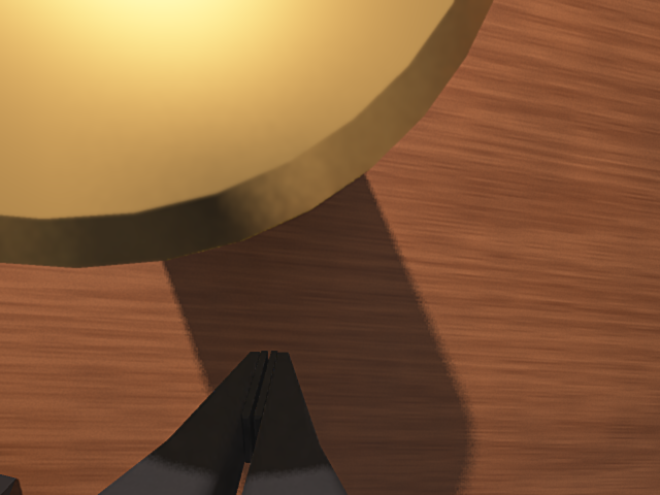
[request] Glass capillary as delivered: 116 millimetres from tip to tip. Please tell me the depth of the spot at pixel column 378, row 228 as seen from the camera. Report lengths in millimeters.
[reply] About 142 millimetres
